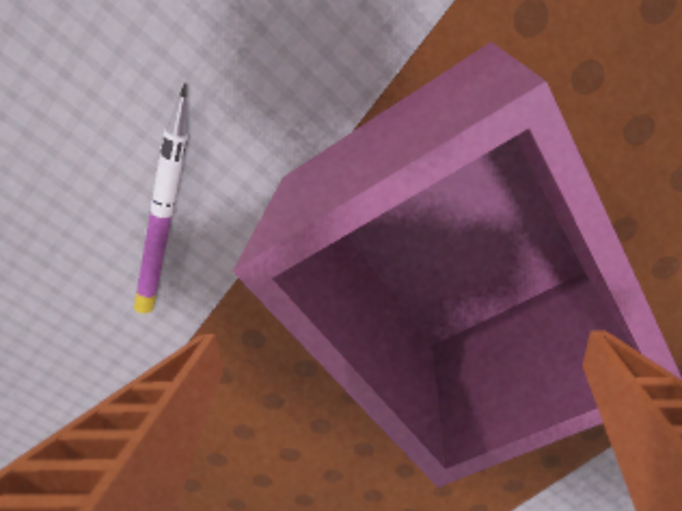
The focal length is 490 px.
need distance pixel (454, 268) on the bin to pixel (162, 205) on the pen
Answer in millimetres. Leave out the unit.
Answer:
116
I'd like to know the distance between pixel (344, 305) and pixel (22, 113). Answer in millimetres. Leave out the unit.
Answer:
135
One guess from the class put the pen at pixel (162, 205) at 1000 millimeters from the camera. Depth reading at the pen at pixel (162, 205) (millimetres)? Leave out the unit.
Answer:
195
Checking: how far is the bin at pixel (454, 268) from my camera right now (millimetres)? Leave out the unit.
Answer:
200
